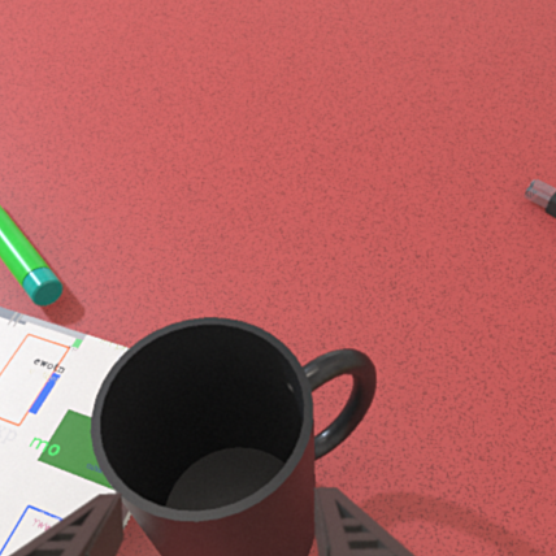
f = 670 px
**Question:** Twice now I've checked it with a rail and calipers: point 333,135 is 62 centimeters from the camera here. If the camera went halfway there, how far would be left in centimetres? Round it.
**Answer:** 31 centimeters.

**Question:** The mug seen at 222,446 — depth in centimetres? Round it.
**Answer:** 43 centimeters.

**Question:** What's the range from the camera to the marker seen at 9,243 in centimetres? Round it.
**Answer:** 53 centimeters.

